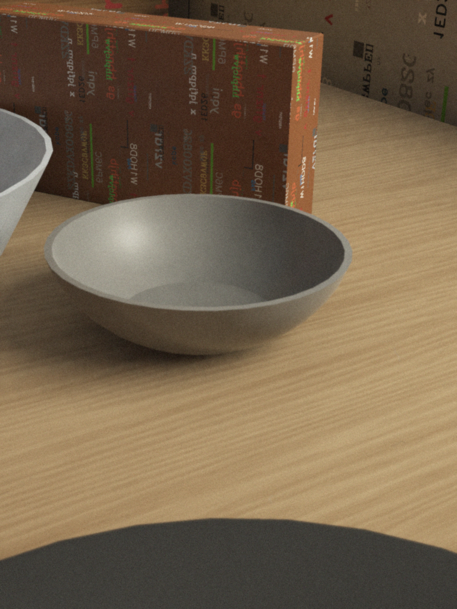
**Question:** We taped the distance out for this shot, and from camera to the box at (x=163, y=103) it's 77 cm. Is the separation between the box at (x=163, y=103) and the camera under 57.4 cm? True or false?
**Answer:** false

